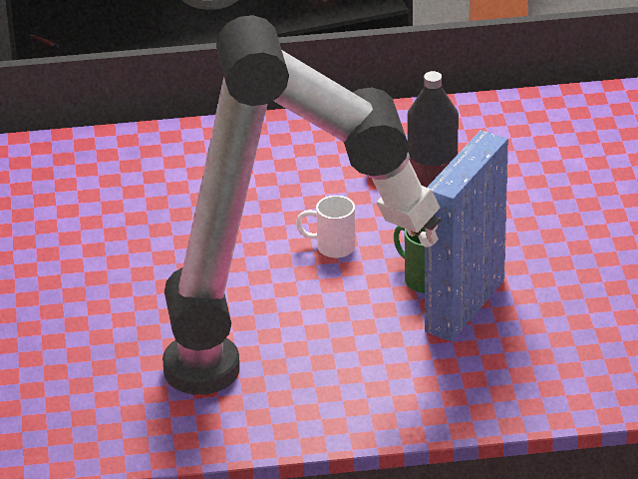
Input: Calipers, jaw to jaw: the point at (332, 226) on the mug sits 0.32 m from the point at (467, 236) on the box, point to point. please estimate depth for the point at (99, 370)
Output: 4.39 m
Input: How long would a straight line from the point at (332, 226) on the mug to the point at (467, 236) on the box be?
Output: 0.32 m
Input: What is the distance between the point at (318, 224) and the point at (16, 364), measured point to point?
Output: 0.59 m
